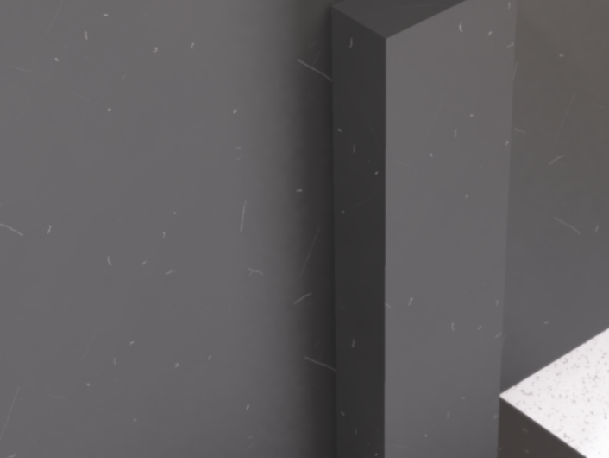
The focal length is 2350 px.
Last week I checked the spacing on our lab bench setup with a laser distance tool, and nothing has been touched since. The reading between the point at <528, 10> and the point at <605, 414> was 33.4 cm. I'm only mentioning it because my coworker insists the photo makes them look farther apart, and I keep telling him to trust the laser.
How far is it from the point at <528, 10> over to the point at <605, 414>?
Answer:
33.4 cm
